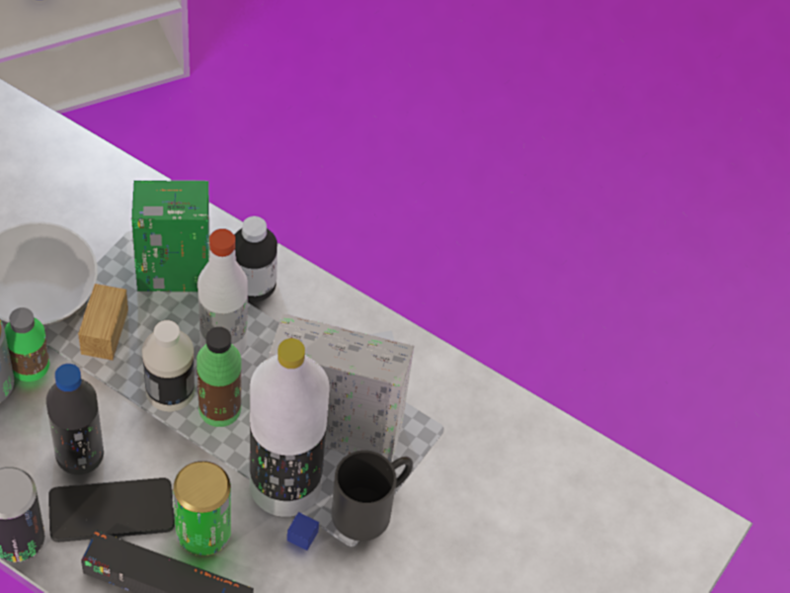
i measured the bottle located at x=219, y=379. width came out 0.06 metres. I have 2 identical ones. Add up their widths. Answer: 0.12 metres.
